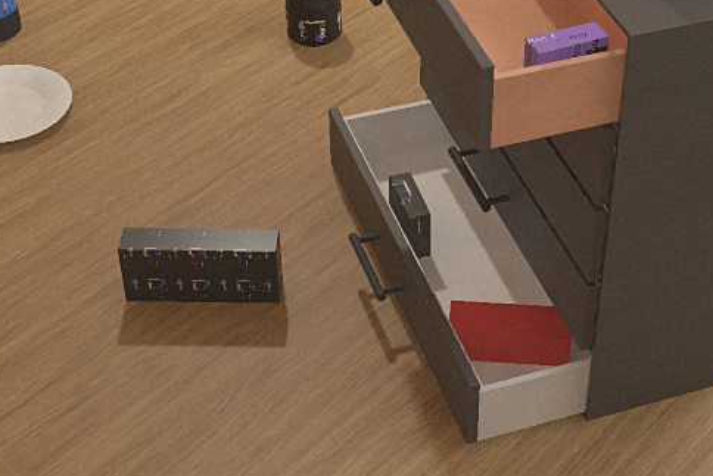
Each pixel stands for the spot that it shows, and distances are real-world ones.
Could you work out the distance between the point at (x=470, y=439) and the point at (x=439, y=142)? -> Around 0.52 metres.
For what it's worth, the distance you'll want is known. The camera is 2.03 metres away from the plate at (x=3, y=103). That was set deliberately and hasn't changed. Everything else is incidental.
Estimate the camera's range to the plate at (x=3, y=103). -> 2.03 metres.
